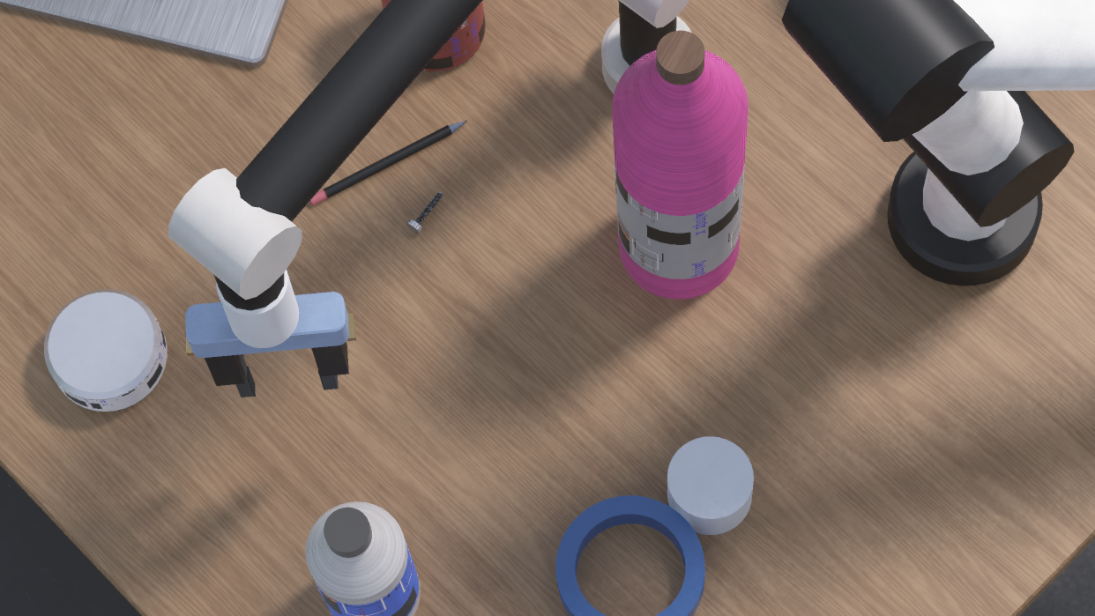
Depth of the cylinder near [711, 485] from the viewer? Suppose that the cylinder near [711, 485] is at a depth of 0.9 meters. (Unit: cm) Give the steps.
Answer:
Distance from the camera: about 90.0 cm (from the question)
There's nothing to calculate: the depth is 90.0 cm.
